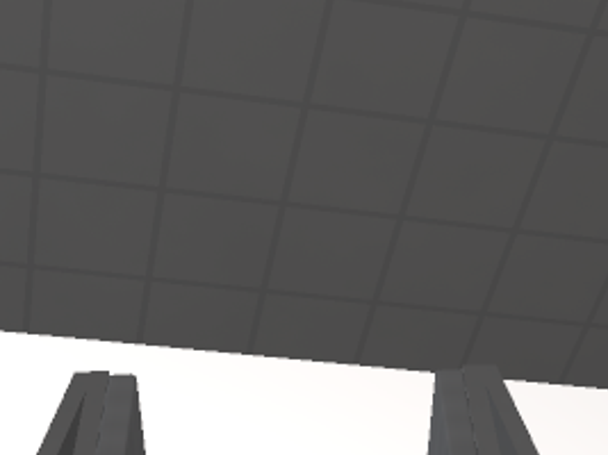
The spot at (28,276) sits 471 mm from the camera.
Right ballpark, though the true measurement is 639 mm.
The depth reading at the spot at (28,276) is 639 mm.
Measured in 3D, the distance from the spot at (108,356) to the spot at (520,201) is 539 mm.
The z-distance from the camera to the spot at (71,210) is 608 mm.
